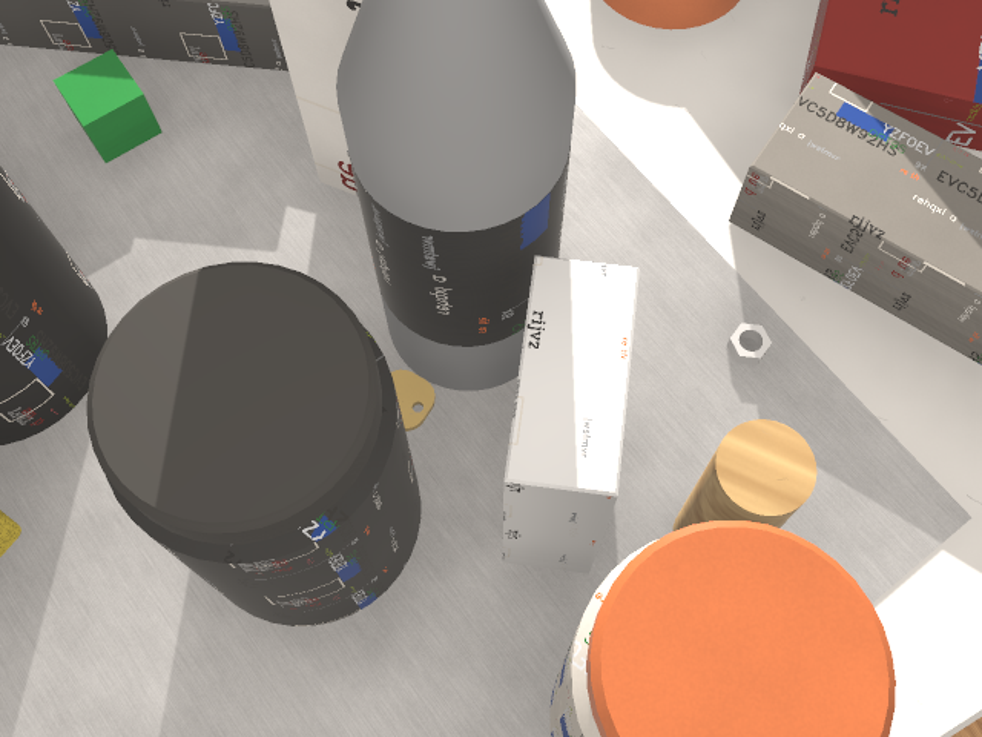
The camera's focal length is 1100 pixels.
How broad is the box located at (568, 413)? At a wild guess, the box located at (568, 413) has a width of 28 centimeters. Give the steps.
Depth: about 28.5 cm
Opposite edges: (514, 408), (623, 421)
Size in pixels = sqrt((623 - 514)^2 + (421 - 408)^2) = 110 px
Real size = depth * size in pixels / focal length = 28.5 * 110 / 1100 = 2.9 cm
